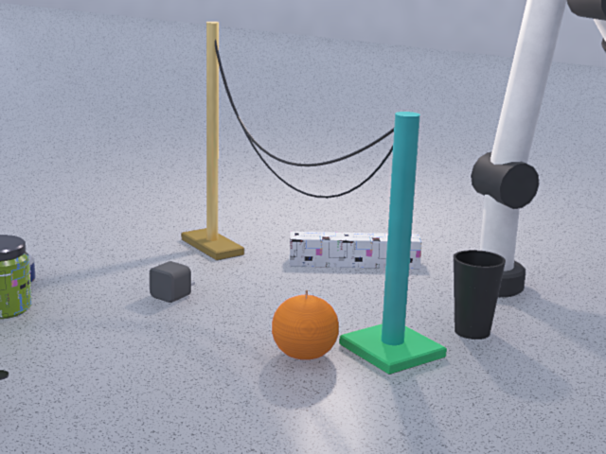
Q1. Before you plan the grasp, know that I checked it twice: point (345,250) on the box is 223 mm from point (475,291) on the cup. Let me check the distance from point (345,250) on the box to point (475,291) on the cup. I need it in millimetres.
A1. 223

